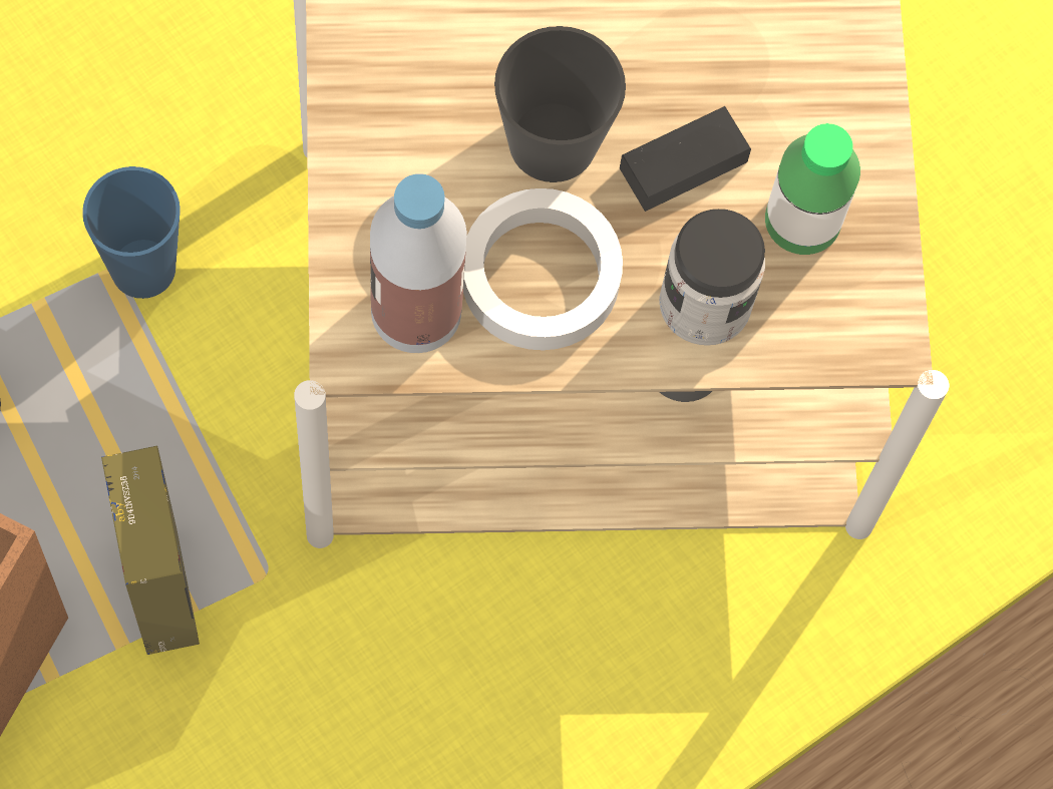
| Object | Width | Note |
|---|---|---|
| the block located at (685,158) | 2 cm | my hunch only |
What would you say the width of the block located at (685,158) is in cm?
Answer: about 4 cm
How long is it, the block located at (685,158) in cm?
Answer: about 8 cm
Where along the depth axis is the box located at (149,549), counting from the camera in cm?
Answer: about 196 cm
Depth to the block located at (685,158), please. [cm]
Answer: about 189 cm
